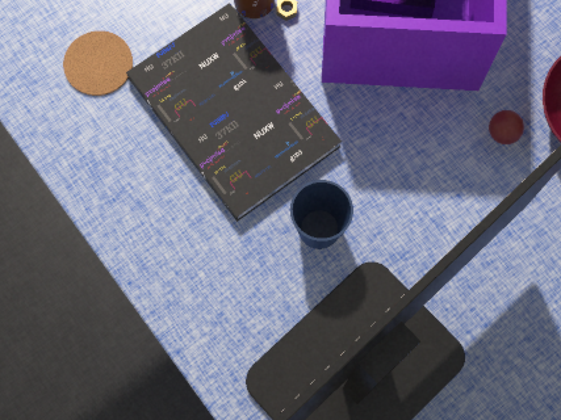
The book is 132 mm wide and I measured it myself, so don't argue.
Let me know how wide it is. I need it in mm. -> 132 millimetres
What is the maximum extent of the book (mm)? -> 193 millimetres.
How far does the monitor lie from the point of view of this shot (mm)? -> The depth is 967 millimetres.
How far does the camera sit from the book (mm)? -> That's 1018 millimetres.
